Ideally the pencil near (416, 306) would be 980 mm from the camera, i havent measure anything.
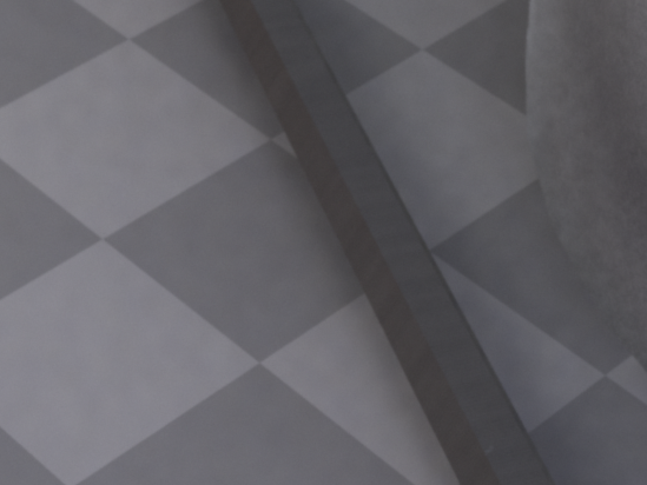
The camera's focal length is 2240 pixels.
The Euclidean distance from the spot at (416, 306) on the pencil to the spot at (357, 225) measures 16 mm.
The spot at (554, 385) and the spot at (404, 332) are 19 mm apart.
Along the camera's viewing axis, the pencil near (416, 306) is 250 mm out.
